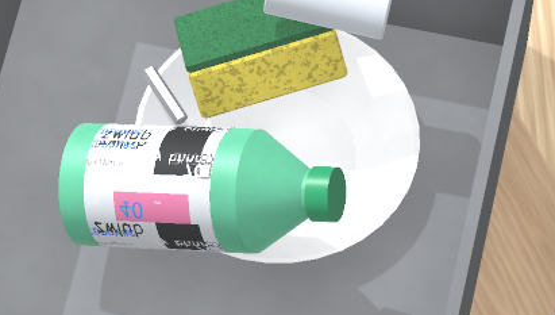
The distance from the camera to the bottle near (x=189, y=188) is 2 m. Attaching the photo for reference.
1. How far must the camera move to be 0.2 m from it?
1.8 m
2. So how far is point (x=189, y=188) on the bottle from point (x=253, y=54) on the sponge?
About 0.11 m
